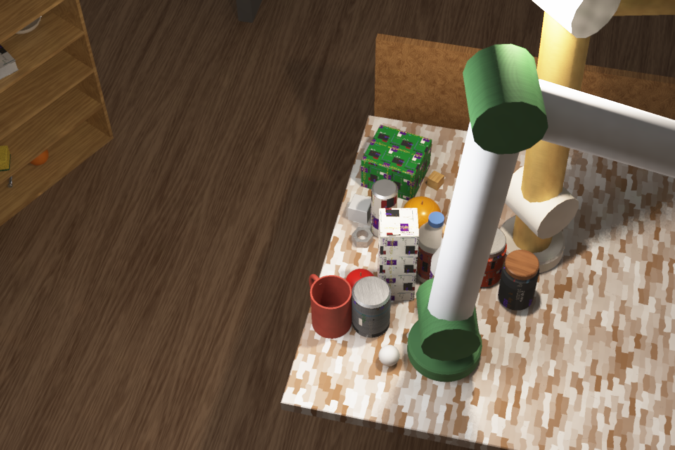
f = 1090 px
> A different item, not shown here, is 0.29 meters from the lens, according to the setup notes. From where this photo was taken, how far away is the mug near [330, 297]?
Estimated at 2.14 meters.
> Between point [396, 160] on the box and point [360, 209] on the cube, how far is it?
Close to 0.13 meters.
